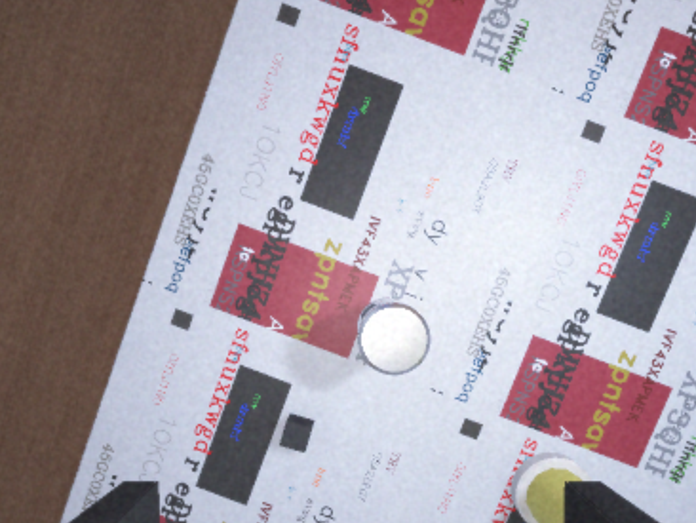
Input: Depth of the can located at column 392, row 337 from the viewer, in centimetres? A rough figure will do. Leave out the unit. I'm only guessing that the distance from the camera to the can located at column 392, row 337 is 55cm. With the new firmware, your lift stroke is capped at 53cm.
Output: 40
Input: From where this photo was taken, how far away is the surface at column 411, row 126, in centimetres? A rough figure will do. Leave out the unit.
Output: 53
